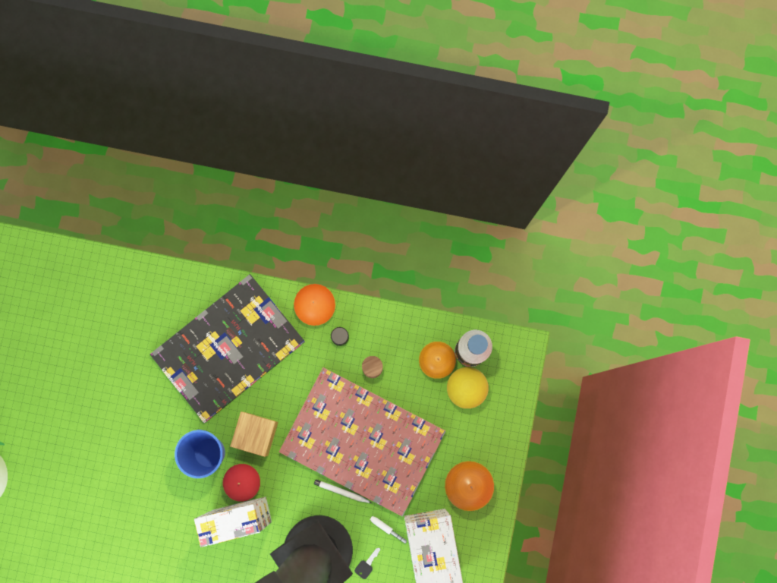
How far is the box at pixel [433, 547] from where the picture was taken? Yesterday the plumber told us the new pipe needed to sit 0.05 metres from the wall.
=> 1.72 metres.
